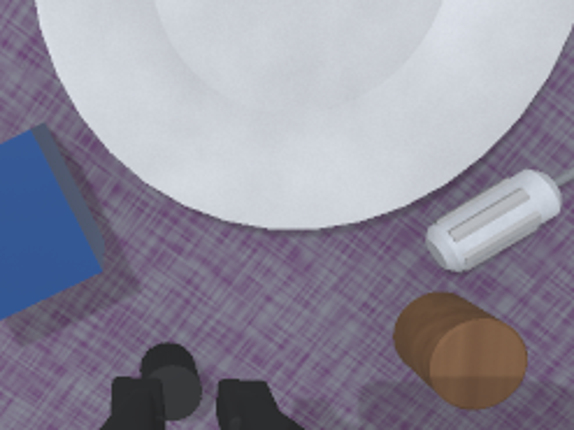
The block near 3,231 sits 8.3 inches from the camera.
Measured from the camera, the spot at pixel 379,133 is 10.5 inches away.
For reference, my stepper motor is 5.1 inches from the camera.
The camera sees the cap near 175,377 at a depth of 9.9 inches.
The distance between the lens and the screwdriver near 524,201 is 10.7 inches.
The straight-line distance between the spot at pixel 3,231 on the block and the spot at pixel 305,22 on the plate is 4.7 inches.
